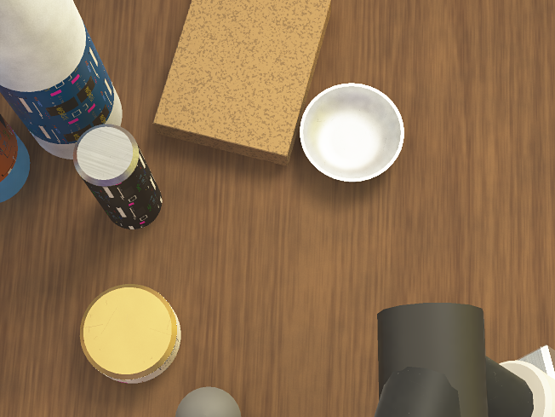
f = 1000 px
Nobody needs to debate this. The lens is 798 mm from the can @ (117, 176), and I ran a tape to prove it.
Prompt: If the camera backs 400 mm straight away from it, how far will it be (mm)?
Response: 1198 mm.

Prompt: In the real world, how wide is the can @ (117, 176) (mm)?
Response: 51 mm.

